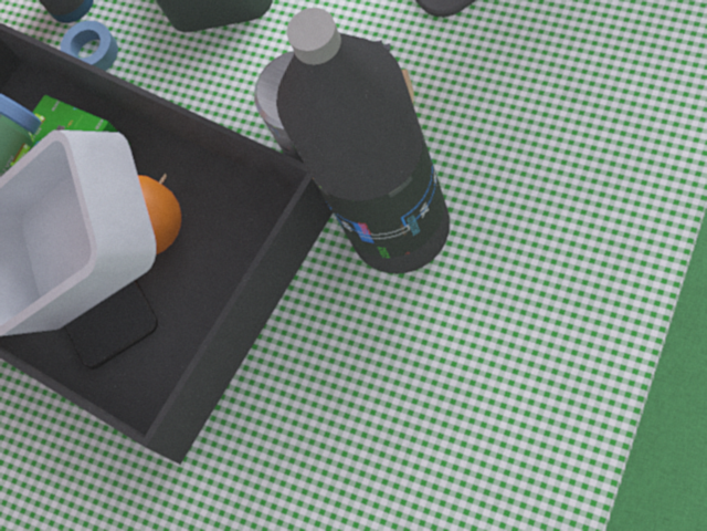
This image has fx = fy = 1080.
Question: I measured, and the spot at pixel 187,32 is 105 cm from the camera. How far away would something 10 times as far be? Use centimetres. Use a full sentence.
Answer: Going by the figure you gave, it's 1050 cm.

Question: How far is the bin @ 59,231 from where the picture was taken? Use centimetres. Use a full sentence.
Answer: The range from the camera to the bin @ 59,231 is 89.7 cm.

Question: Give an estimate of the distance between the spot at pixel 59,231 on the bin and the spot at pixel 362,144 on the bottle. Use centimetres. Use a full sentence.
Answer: The 3D distance between the spot at pixel 59,231 on the bin and the spot at pixel 362,144 on the bottle comes to 32.4 cm.

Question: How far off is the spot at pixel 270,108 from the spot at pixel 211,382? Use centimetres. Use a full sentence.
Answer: Measured point to point, the spot at pixel 211,382 and the spot at pixel 270,108 are 22.7 cm apart.

